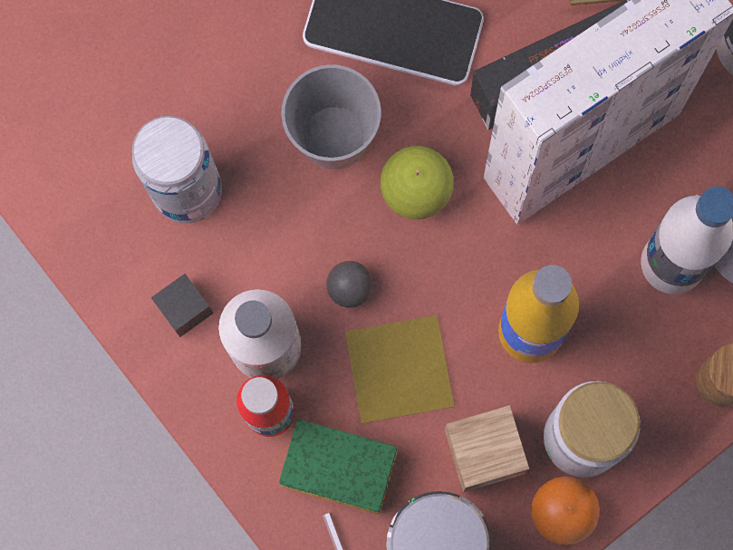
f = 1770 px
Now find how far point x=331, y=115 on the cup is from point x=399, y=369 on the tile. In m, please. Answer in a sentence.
As the crow flies, point x=399, y=369 on the tile to point x=331, y=115 on the cup is 0.25 metres.

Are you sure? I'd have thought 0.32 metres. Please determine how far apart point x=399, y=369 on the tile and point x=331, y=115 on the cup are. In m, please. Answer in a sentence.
Taking depth into account, point x=399, y=369 on the tile and point x=331, y=115 on the cup are 0.25 metres apart.

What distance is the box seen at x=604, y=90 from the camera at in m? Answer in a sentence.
The distance from the camera to the box seen at x=604, y=90 is 1.36 metres.

